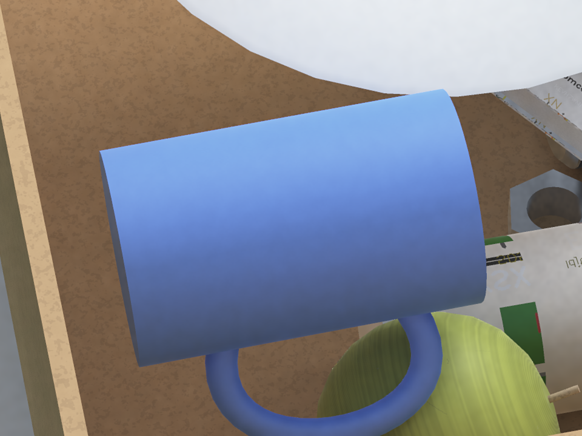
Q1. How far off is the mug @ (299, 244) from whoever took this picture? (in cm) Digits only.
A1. 91.1

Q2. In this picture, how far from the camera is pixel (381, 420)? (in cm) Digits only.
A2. 94.9

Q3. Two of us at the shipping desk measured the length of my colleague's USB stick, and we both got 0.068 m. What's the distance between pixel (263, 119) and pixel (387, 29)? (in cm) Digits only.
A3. 17.8

